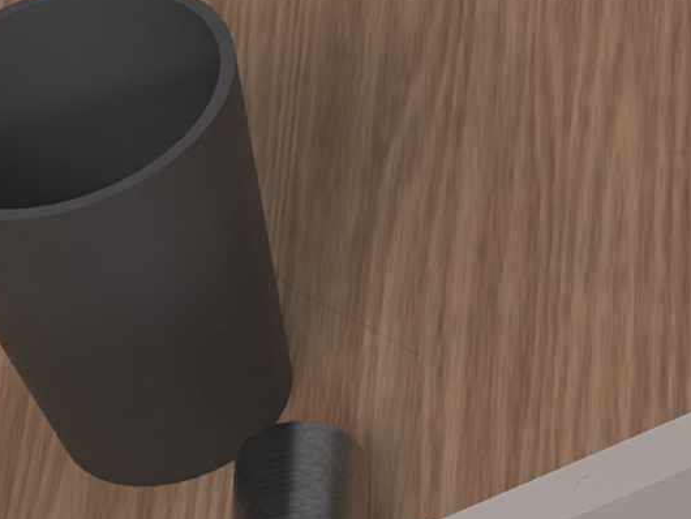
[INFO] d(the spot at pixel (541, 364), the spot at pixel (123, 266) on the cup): 96 mm
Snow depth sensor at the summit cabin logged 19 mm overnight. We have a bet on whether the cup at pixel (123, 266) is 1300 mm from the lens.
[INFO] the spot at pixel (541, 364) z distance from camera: 904 mm
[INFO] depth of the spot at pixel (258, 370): 899 mm
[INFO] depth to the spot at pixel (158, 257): 860 mm
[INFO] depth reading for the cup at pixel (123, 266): 858 mm
